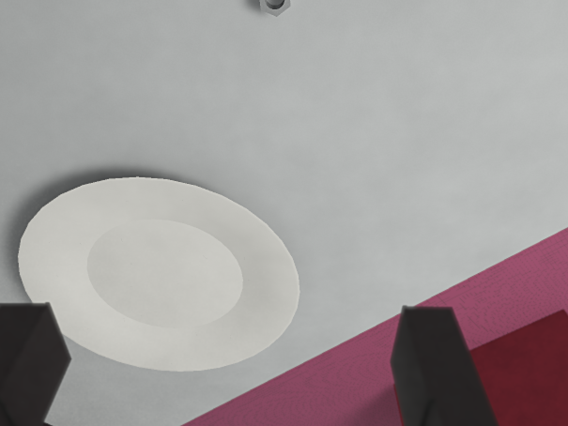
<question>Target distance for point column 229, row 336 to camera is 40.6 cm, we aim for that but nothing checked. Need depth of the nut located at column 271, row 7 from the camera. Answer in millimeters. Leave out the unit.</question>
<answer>302</answer>
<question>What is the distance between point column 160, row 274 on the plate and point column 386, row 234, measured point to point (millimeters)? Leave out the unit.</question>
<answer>220</answer>
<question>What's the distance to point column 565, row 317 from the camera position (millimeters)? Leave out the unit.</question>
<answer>1495</answer>
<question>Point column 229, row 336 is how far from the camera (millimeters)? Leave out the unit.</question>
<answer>504</answer>
